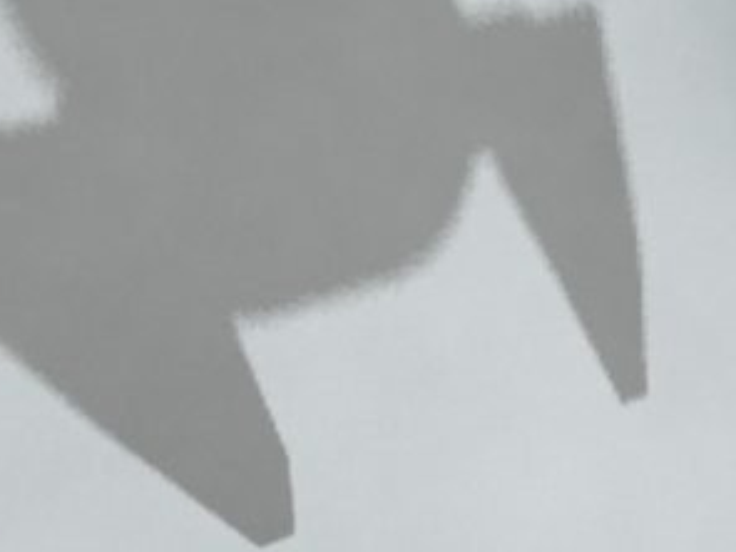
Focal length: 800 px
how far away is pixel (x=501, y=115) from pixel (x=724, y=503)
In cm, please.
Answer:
8.8cm
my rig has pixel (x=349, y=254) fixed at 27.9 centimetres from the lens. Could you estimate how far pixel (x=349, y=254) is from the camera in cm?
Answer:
27.9cm
